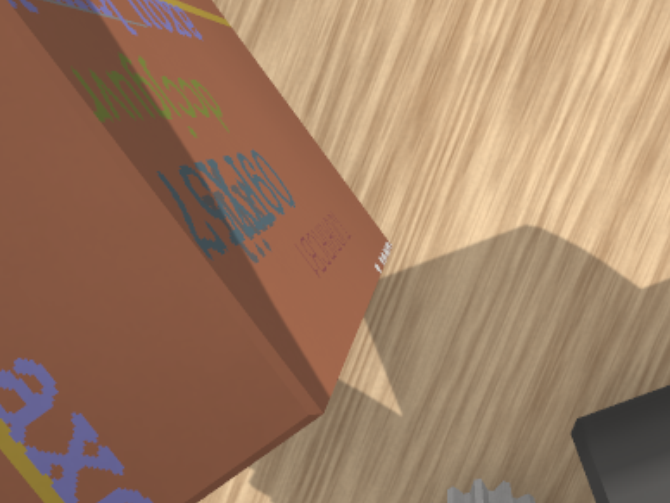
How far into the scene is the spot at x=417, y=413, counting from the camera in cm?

17.5 cm

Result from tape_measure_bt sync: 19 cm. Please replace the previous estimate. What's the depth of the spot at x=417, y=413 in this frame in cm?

19 cm

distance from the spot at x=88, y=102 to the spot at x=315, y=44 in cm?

10.2 cm

